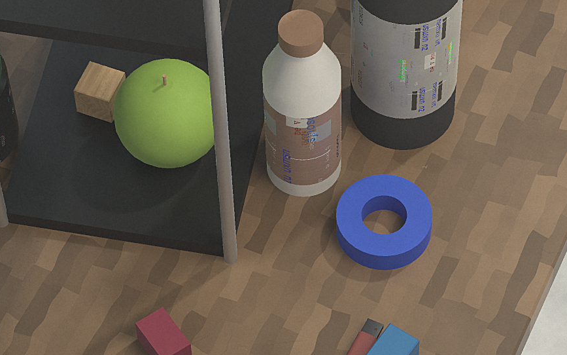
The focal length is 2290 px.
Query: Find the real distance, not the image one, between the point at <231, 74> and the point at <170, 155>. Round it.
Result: Approx. 0.1 meters
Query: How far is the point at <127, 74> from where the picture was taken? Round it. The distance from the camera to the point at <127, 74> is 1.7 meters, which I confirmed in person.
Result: 1.7 meters
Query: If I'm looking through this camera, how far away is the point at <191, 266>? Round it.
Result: Approx. 1.6 meters
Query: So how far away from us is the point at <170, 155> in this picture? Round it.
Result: Approx. 1.6 meters
